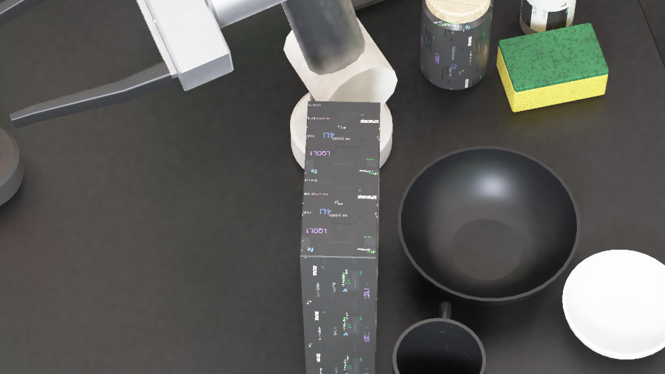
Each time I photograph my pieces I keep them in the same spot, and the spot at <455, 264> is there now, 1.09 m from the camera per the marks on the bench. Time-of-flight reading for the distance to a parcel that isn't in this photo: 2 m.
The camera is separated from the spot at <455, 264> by 1.09 m.
